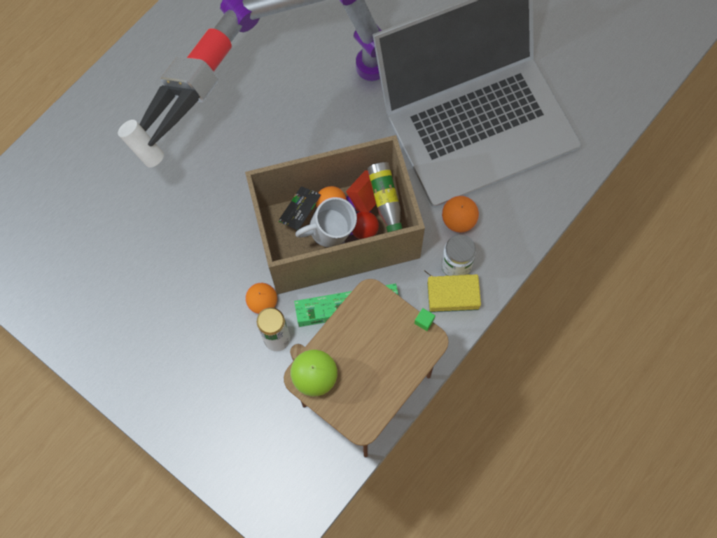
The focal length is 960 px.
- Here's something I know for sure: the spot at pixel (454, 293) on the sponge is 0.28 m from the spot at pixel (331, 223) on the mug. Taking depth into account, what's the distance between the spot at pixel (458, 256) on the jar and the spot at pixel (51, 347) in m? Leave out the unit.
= 0.83
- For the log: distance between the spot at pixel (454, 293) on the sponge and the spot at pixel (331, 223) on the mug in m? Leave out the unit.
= 0.28
